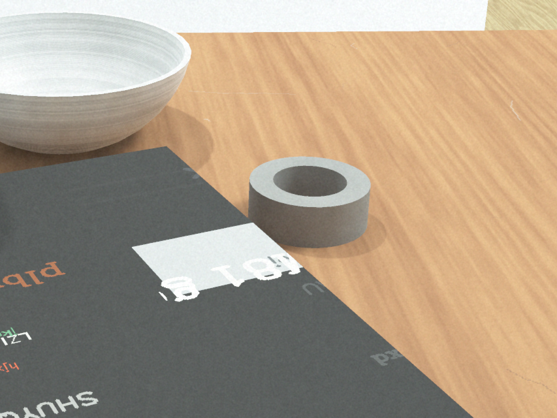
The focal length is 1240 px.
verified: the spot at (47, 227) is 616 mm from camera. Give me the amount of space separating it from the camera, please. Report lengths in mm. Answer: 616
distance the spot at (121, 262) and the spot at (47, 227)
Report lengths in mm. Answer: 52
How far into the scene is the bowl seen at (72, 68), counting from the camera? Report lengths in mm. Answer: 887
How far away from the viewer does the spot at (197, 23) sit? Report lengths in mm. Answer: 3915
